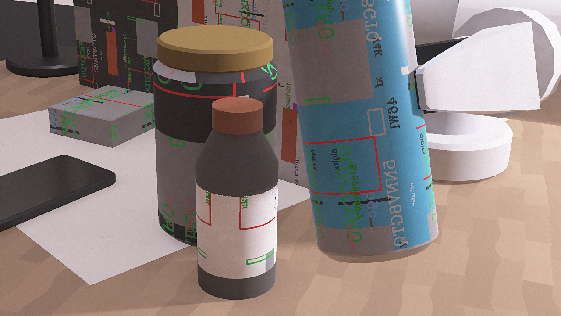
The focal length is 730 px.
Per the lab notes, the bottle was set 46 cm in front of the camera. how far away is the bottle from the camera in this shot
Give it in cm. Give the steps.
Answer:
Distance from the camera = 46.0 cm (your figure)
Answer: 46.0 cm
